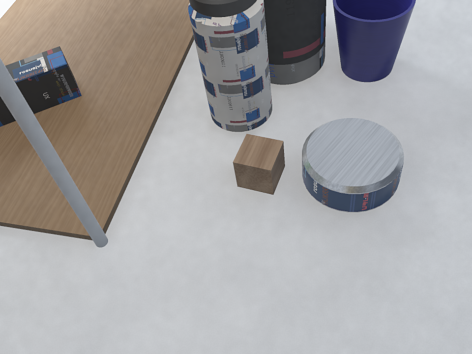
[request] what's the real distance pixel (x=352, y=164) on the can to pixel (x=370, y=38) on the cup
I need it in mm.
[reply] 137 mm
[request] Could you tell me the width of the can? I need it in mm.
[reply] 82 mm
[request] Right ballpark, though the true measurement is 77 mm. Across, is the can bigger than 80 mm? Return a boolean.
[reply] false
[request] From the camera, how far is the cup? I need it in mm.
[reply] 448 mm
